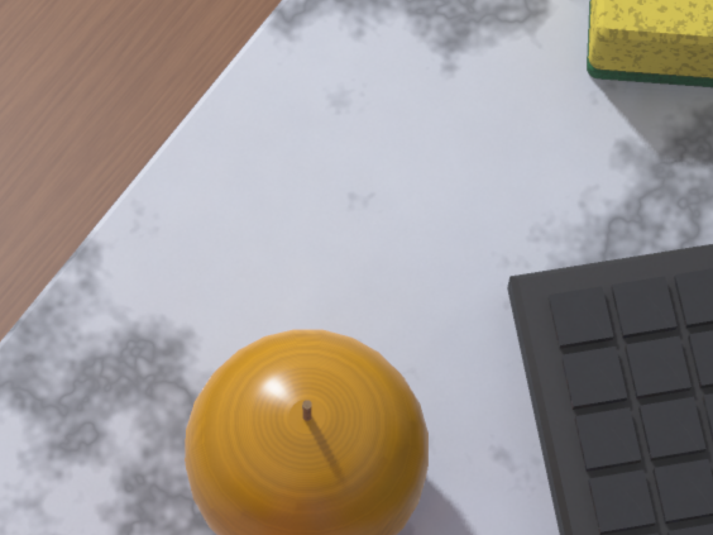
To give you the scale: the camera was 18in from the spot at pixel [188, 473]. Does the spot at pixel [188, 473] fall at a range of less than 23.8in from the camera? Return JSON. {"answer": true}
